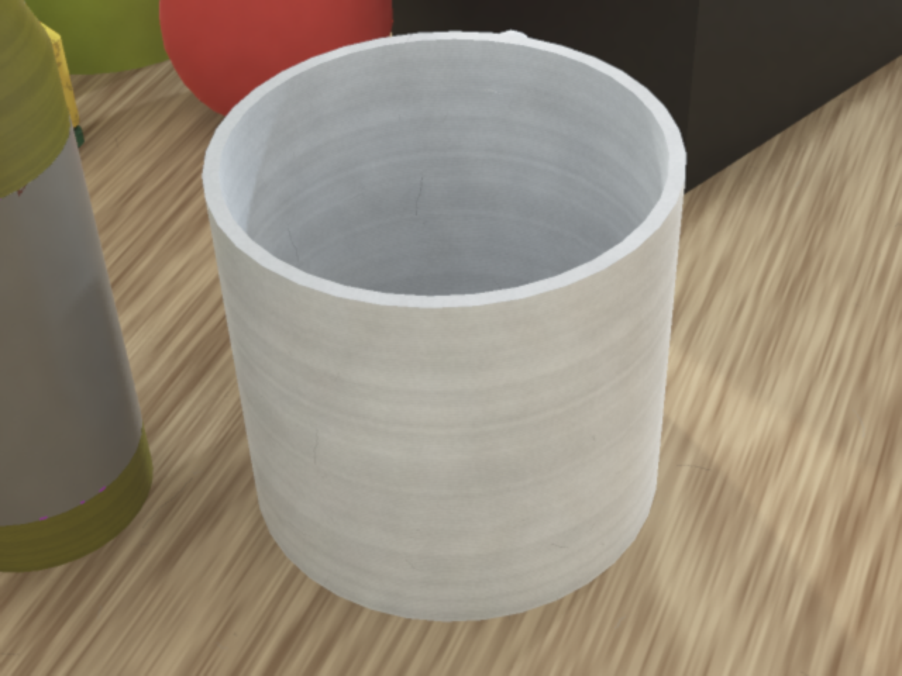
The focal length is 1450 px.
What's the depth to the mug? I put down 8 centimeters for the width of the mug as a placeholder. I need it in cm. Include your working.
Actual span ~ 8.4 cm
Opposite edges: (228, 330), (669, 322)
Span in the image = sqrt((669 - 228)**2 + (330 - 322)**2) = 441 px
Depth = focal length * actual span / span in the image = 1450 * 8.4 / 441 = 27.6 cm
